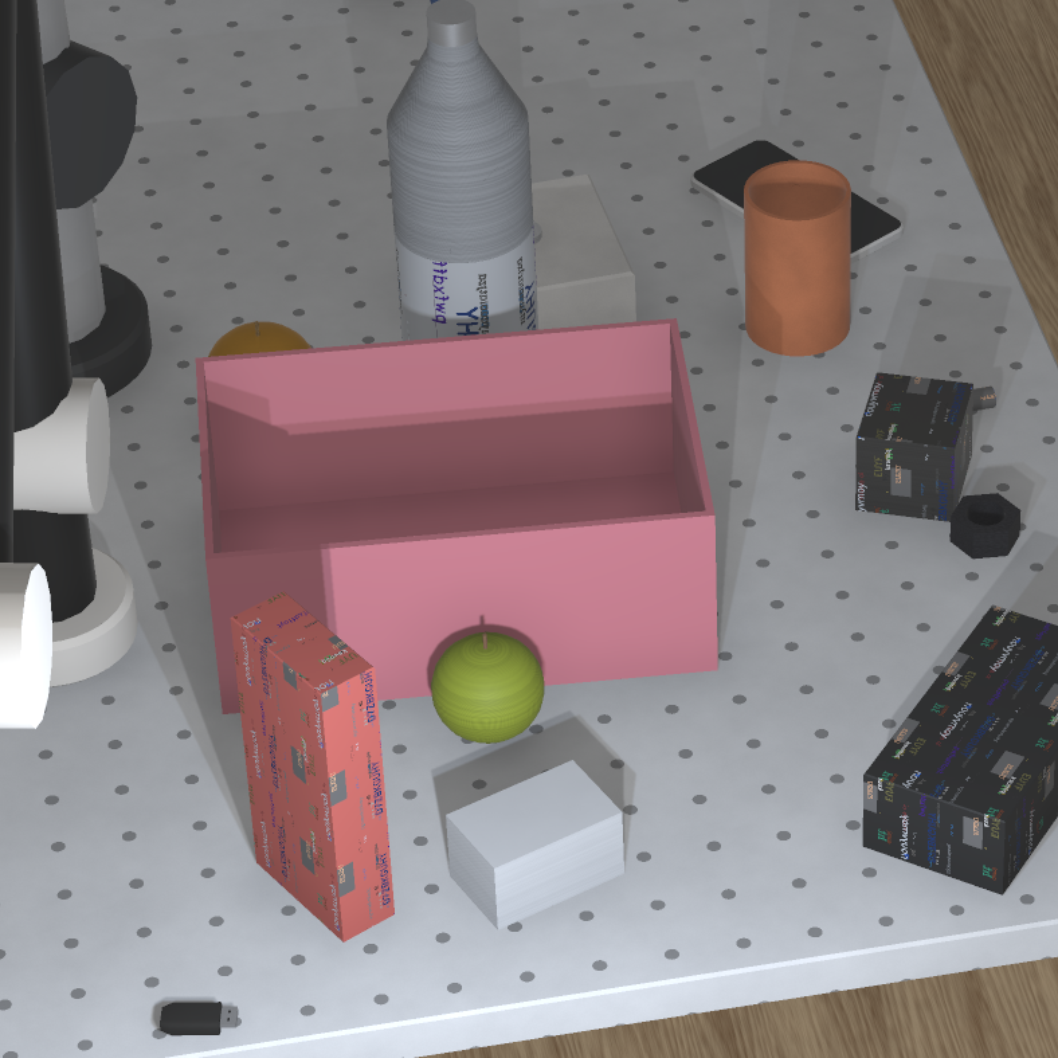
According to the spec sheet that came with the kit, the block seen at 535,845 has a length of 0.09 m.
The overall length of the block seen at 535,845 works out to 0.09 m.
